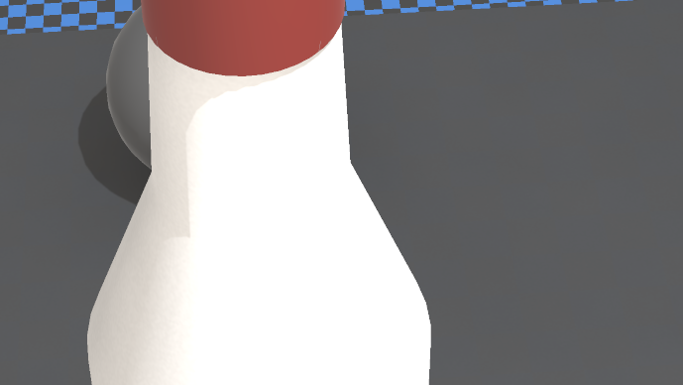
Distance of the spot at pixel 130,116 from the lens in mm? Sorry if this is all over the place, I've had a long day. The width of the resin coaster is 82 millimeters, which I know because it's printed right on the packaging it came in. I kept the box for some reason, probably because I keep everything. 539 millimeters
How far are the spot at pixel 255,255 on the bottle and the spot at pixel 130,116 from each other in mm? 227 millimeters
